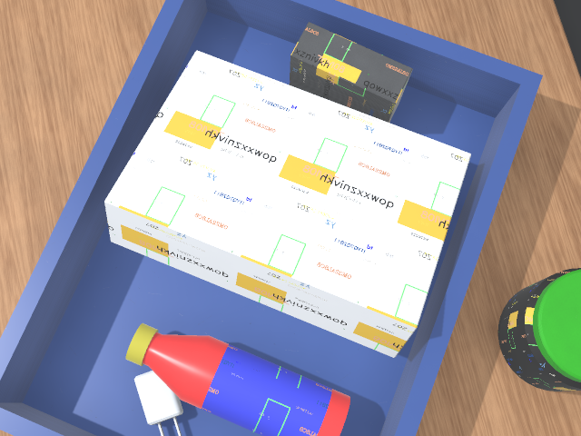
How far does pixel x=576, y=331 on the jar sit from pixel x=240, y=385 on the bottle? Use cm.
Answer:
23.9 centimetres.
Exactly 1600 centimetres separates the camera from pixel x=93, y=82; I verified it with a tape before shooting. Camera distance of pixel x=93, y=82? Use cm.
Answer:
It looks closer to 67.5 centimetres, so I'd double-check that 1600 centimetres.
